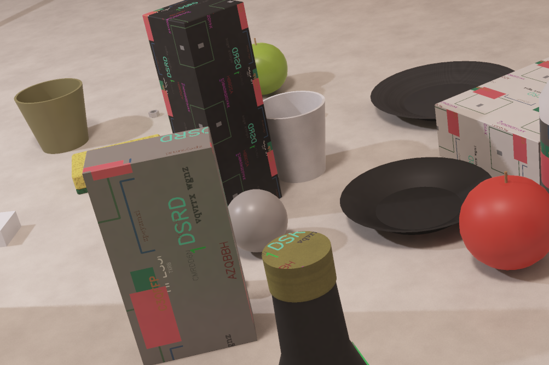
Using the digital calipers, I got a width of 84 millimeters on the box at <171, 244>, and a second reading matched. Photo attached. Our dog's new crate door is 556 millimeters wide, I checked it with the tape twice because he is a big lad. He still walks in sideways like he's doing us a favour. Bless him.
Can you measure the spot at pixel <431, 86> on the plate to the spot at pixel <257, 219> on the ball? 386 millimeters.
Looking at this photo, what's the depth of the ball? 693 millimeters.
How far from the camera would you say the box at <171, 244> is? 566 millimeters.
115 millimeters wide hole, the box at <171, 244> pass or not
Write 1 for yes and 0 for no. 1
